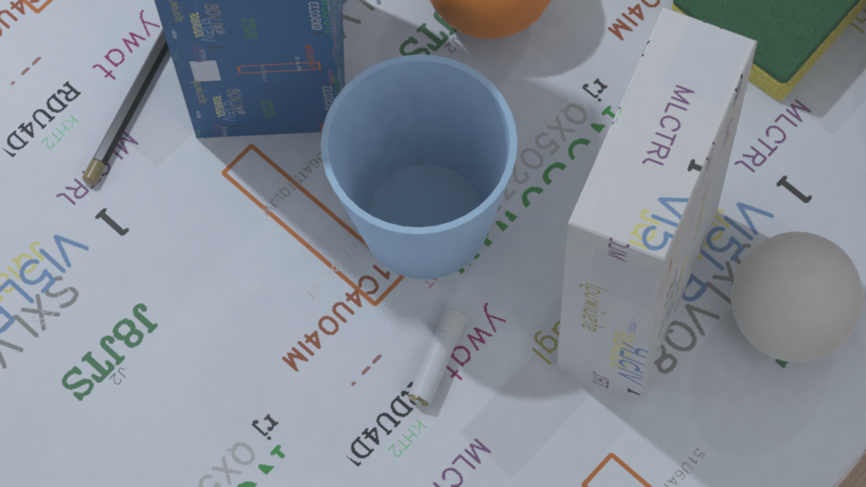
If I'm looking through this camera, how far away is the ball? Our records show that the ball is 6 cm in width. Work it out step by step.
Real size: about 6.0 cm, as given
Endpoints: (738, 325), (855, 267)
Size in the image = sqrt((855 - 738)^2 + (325 - 267)^2) = 131 px
Focal length: about 2250 px
Distance from the camera = focal length * real size / size in the image = 2250 * 6.0 / 131 = 103.1 cm
